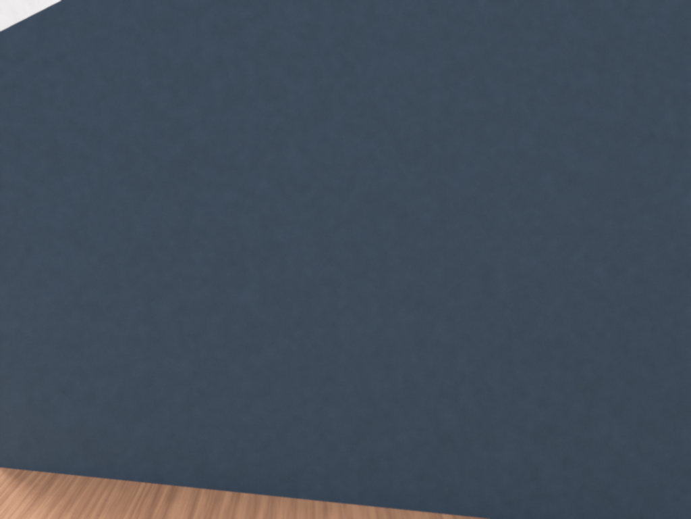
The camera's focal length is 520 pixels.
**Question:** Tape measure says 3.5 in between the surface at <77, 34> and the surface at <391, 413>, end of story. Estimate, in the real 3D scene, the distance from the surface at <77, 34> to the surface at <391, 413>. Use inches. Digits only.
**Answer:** 3.5

